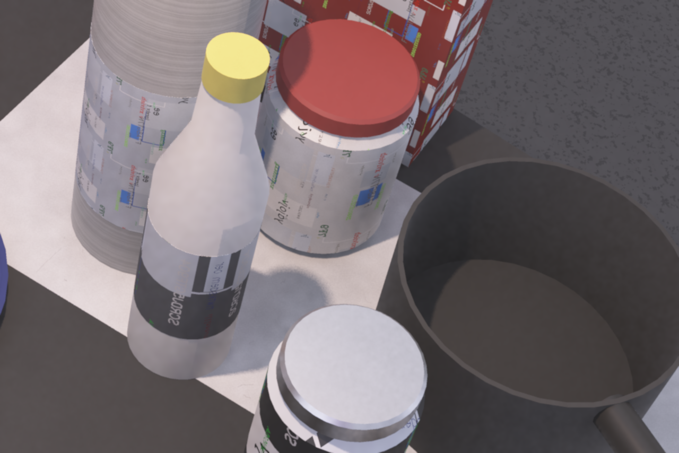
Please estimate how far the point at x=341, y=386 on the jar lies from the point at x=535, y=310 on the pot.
Approximately 10.3 in.
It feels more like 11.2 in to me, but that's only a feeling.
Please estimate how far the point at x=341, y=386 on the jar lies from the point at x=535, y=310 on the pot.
That's roughly 10.3 in.
